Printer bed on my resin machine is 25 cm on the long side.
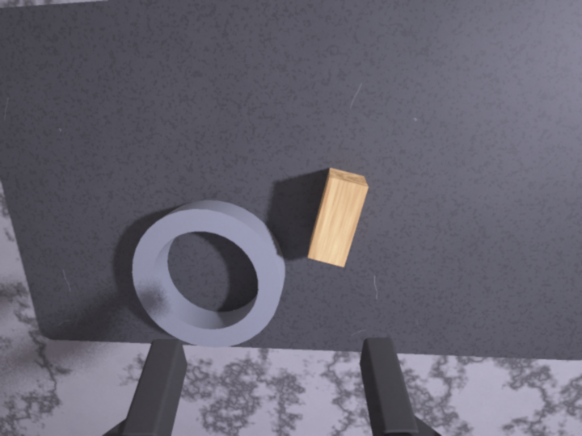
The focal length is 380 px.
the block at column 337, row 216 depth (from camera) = 22.9 cm
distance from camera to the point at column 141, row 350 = 32 cm
